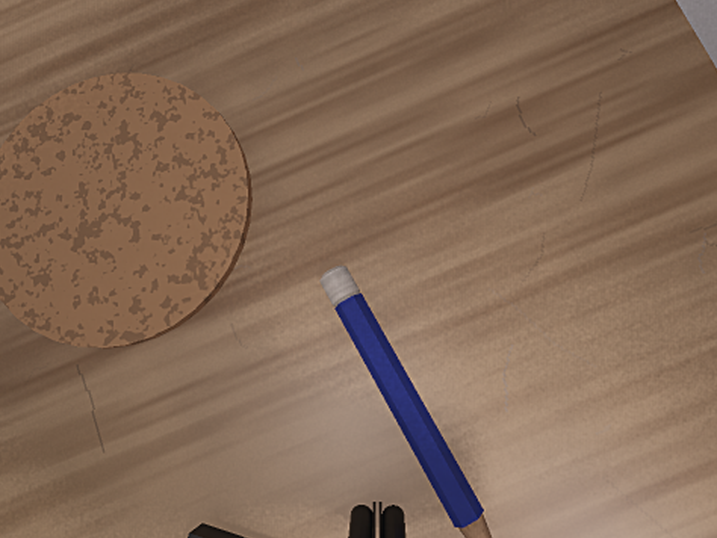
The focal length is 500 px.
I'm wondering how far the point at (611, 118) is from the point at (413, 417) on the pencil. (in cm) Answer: 11.4
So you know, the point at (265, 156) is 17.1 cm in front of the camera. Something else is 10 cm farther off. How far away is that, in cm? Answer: 27.1
